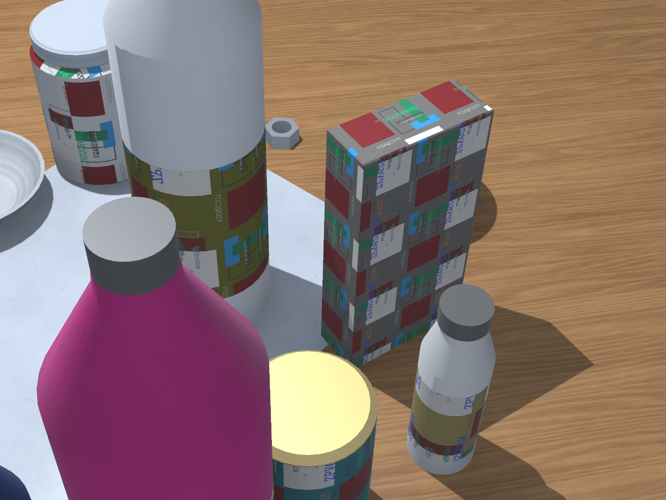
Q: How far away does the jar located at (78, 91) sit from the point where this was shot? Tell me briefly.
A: Measured from the camera, the jar located at (78, 91) is 713 mm away.
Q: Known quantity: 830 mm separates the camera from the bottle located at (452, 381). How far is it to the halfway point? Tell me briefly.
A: That comes to 415 mm.
